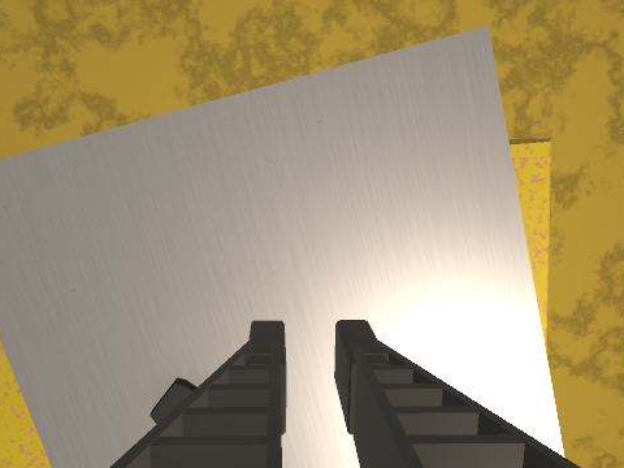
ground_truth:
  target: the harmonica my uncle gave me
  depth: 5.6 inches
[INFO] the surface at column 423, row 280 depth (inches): 12.6
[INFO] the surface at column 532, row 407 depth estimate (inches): 13.6
